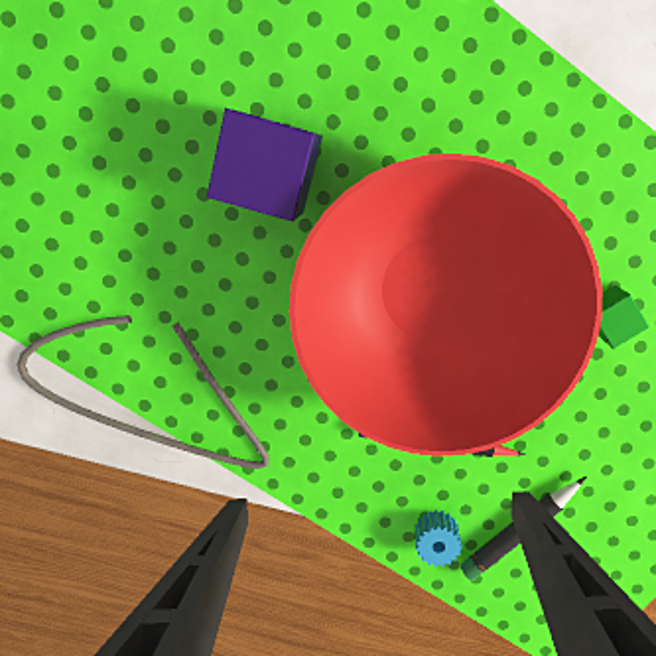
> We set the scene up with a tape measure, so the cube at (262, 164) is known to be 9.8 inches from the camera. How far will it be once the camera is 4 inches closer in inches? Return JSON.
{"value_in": 5.8}
